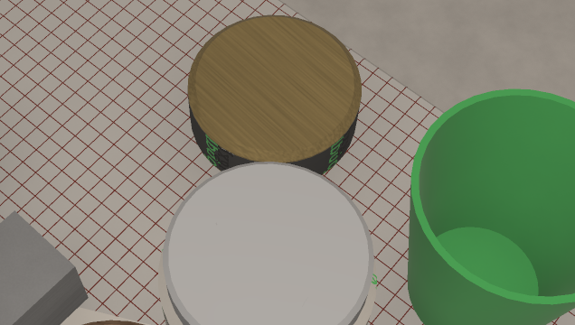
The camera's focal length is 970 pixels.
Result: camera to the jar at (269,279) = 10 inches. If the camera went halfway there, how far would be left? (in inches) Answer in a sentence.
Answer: That comes to 5 inches.
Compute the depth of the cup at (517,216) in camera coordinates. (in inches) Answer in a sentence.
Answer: Measured from the camera, the cup at (517,216) is 14 inches away.
